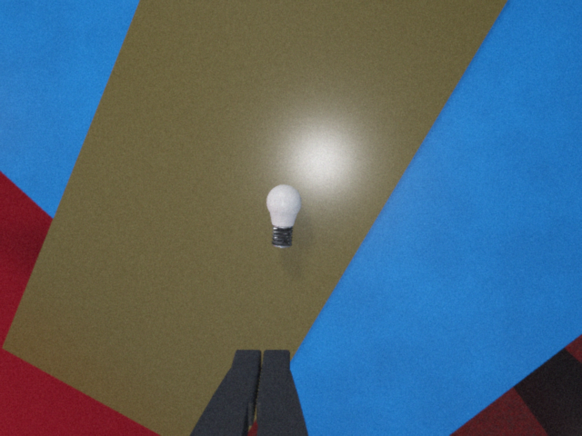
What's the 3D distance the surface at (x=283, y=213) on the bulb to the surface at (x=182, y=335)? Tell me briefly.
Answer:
roughly 15.3cm
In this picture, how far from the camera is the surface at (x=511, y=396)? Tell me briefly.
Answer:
It's about 110.3cm away.
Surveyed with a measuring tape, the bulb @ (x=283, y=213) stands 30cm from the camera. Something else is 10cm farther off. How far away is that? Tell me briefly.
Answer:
That would be 40cm.
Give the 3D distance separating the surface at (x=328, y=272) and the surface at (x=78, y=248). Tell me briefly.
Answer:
I get 22.1cm.
